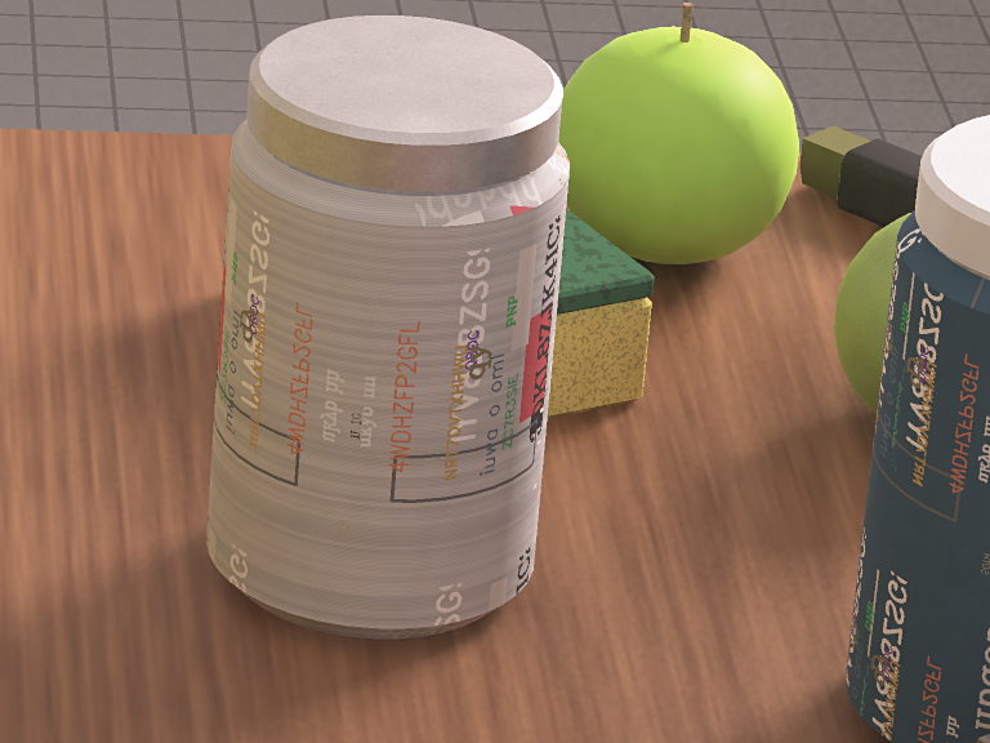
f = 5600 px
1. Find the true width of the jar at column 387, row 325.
0.07 m.
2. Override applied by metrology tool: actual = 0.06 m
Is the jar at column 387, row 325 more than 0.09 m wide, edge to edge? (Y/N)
N.
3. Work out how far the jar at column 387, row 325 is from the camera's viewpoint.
0.99 m.
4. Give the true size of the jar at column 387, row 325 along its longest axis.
0.11 m.
